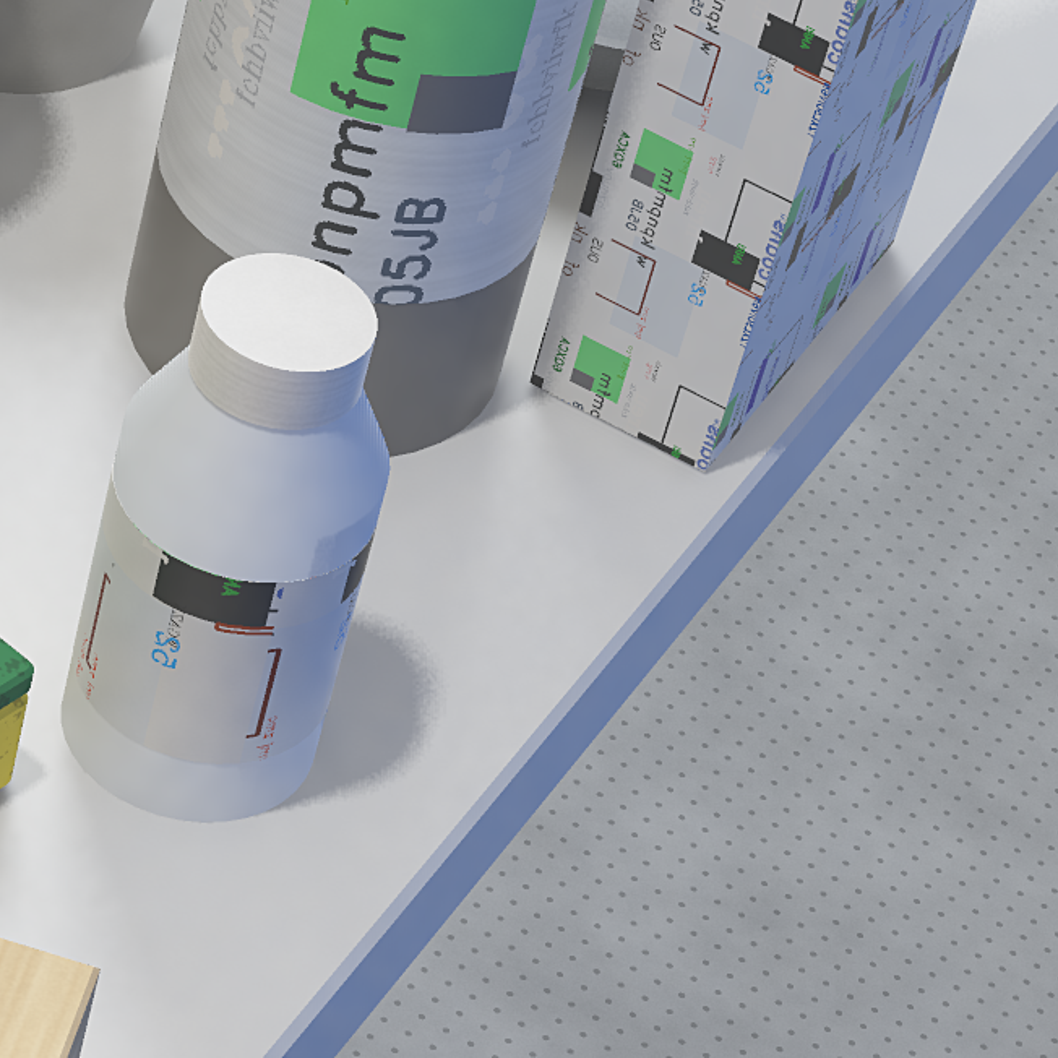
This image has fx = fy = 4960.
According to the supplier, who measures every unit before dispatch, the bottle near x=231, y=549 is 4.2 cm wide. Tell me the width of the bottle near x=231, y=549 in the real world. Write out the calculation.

True size = 4.2 cm (as stated)
So the width is 4.2 cm.
